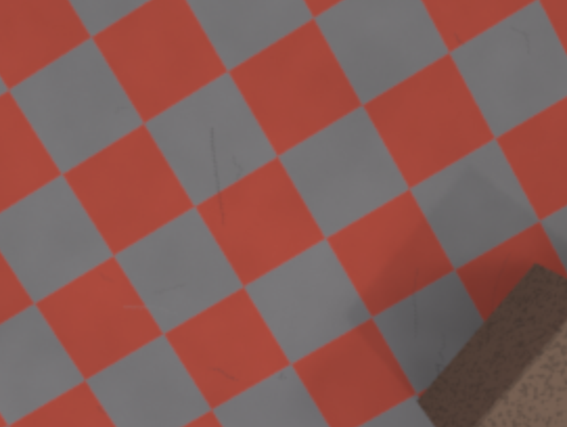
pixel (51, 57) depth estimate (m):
0.27
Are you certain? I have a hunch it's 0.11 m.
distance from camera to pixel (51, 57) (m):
0.27
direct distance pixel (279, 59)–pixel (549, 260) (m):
0.11
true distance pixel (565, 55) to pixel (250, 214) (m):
0.11
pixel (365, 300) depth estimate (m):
0.29
